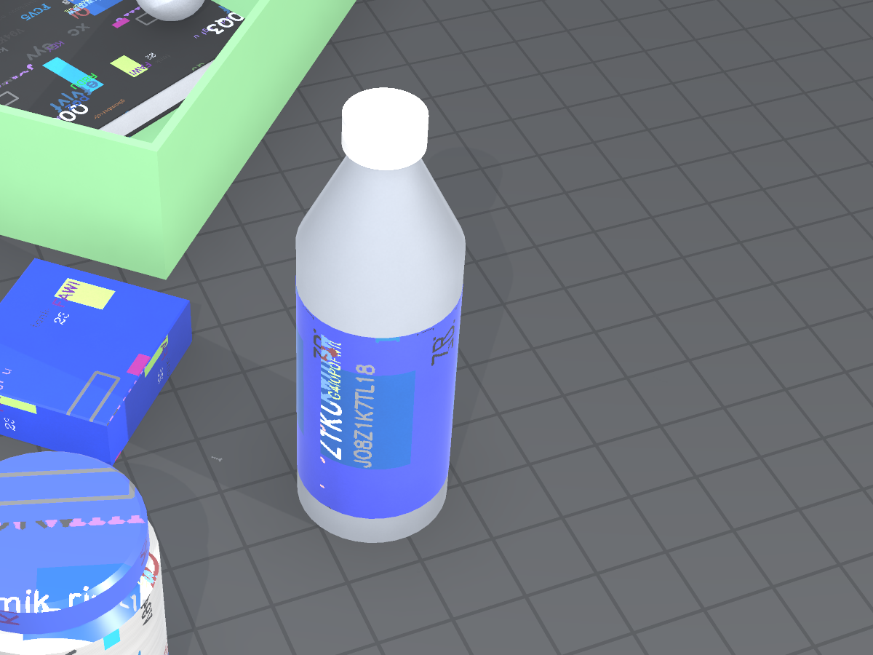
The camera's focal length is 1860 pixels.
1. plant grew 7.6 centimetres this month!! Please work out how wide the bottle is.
About 6.1 centimetres
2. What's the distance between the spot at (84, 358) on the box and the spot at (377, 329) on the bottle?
About 17.1 centimetres
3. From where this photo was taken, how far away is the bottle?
About 66.9 centimetres
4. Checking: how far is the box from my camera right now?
About 78.3 centimetres
